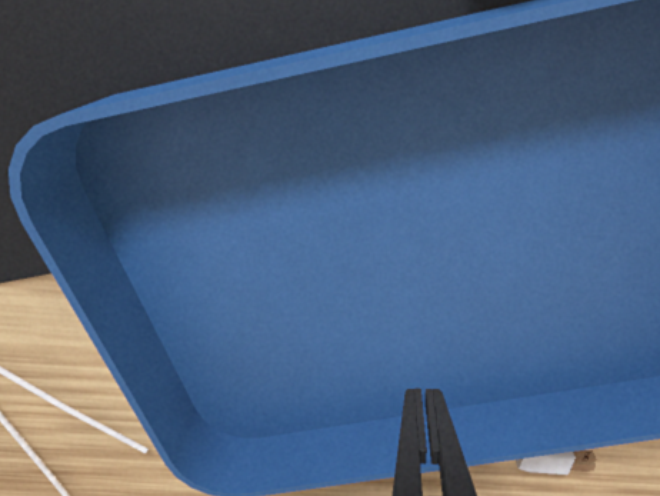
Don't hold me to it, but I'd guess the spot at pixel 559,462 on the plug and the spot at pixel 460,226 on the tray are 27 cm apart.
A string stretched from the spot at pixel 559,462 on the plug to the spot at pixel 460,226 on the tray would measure 17 cm.
